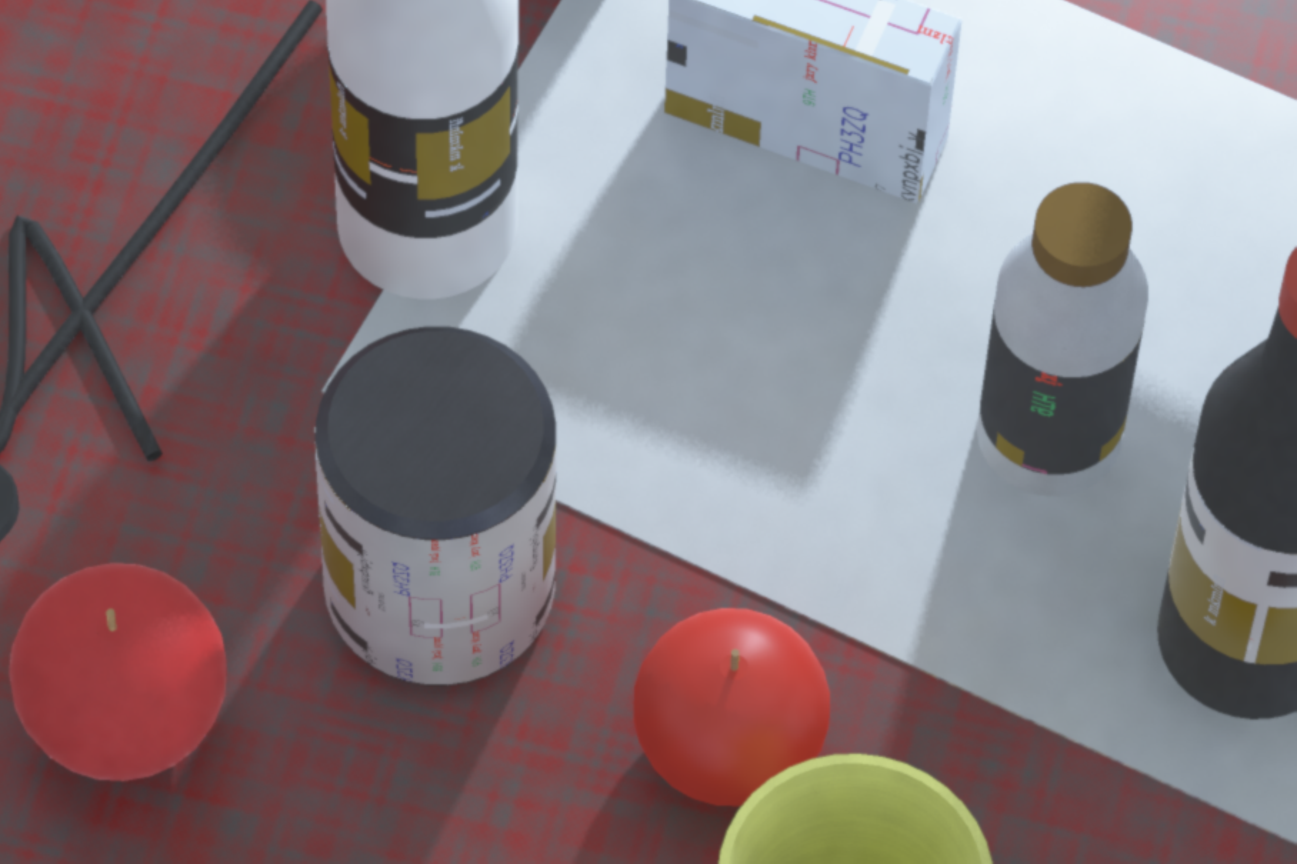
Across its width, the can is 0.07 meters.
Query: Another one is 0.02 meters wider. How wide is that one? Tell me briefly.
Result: It works out to 0.09 meters.
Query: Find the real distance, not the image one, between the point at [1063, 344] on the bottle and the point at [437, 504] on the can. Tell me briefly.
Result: 0.2 meters
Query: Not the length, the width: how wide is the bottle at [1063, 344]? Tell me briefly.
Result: 0.05 meters
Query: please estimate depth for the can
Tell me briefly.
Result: It's 1.75 meters away.
